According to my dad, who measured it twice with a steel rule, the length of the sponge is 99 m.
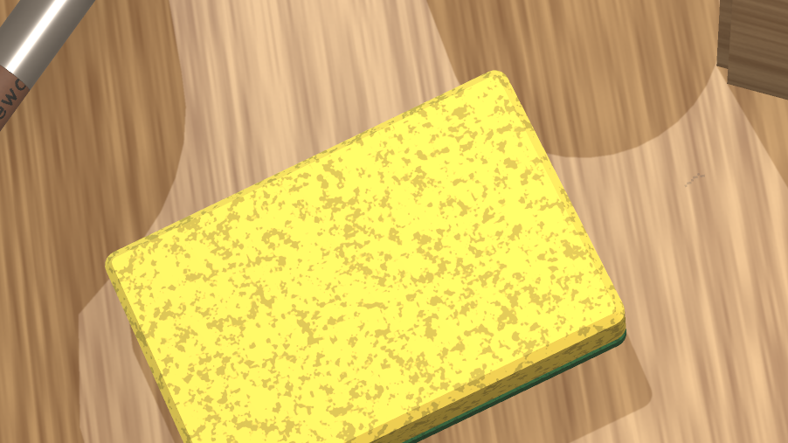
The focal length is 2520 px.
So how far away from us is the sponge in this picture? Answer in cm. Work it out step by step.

99 m can't be right, so I'll go by the picture.
Actual size ≈ 9.9 cm
Edge pixels: (162, 396), (569, 200)
Size in the image = √((569 − 162)² + (396 − 200)²) = 452 px
Depth = focal length × actual size / size in the image = 2520 × 9.9 / 452 = 55.2 cm
